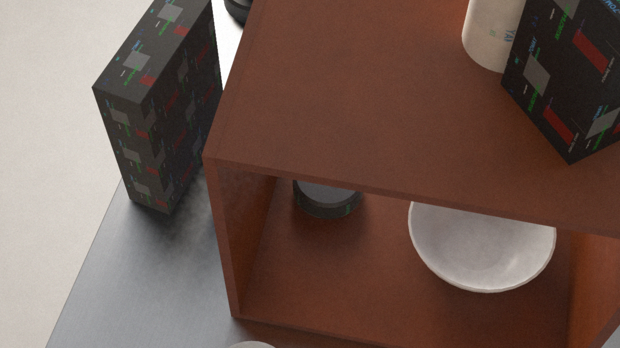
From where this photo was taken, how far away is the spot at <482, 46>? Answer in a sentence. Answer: It's roughly 723mm from the lens.
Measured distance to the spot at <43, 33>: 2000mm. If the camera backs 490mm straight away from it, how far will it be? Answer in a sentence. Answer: Going by the figure you gave, it's 2490mm.
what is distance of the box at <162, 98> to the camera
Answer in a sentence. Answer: The camera is 905mm from the box at <162, 98>.
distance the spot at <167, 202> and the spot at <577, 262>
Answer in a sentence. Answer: I get 479mm.
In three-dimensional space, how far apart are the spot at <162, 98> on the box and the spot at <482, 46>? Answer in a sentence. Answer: I get 350mm.
